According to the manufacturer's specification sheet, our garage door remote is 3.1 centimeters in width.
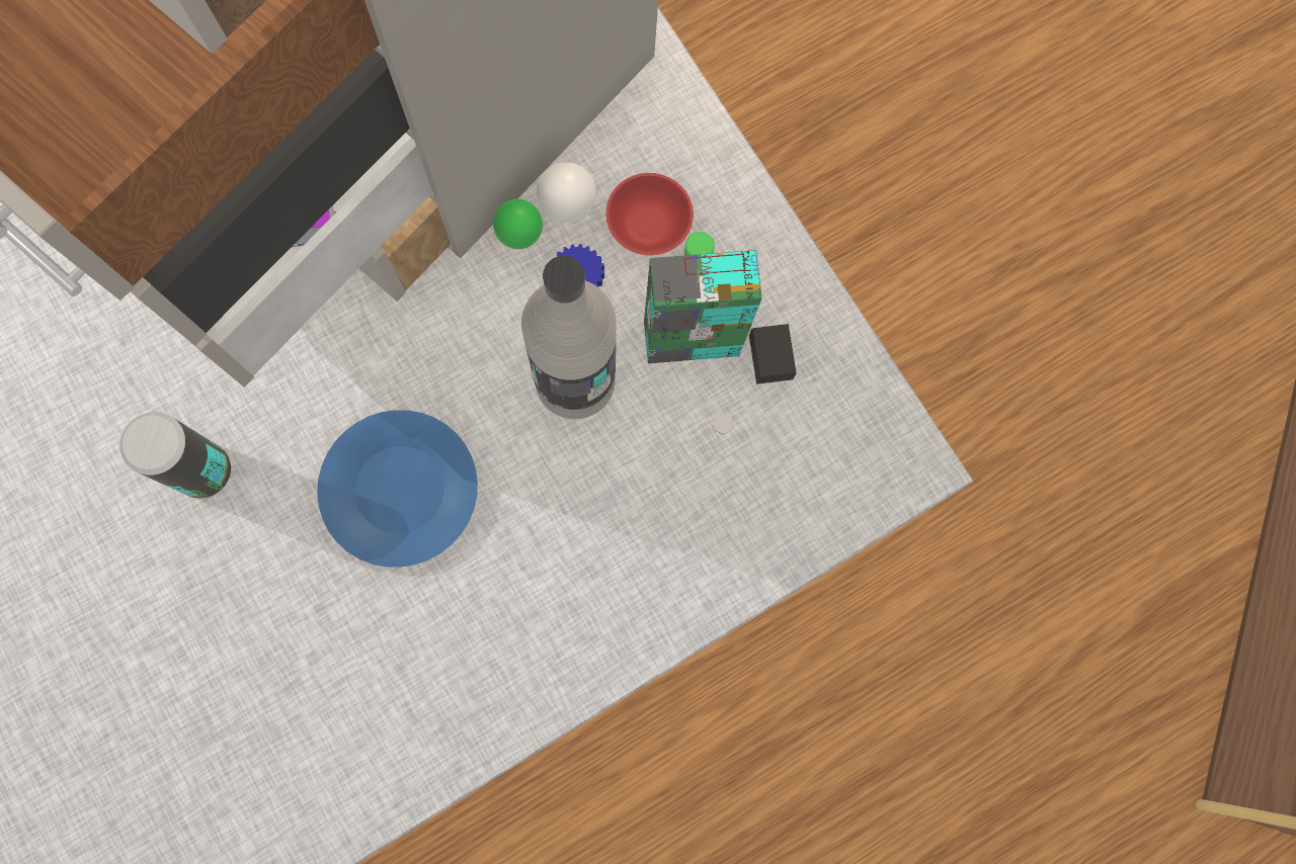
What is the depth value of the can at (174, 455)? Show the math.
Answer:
Real size ≈ 5.0 cm
Endpoints: (162, 482), (189, 428)
Size in the image = √((189 - 162)² + (482 - 428)²) = 60 px
Focal length ≈ 1230 px
Distance from the camera = focal length × real size / size in the image = 1230 × 5.0 / 60 = 102.5 cm
